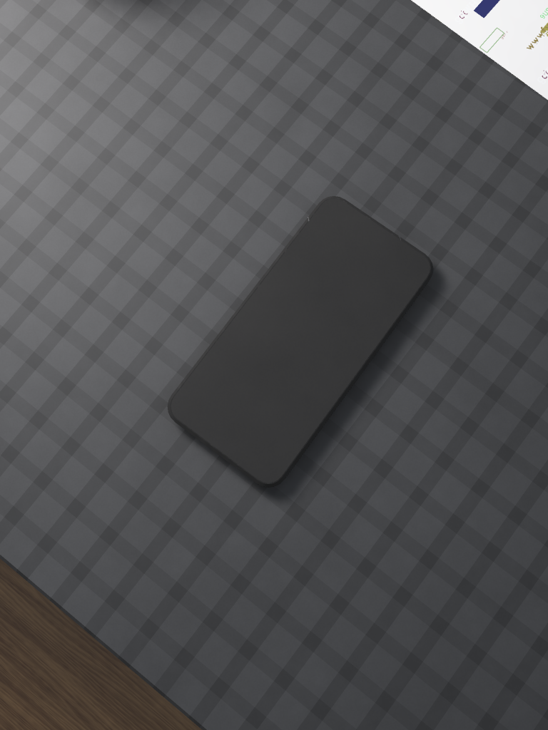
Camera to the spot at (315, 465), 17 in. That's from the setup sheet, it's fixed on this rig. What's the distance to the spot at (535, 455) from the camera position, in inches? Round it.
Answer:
17
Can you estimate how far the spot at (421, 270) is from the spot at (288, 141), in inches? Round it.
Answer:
5
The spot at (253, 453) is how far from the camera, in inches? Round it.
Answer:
17
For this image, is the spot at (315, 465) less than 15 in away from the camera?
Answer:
no
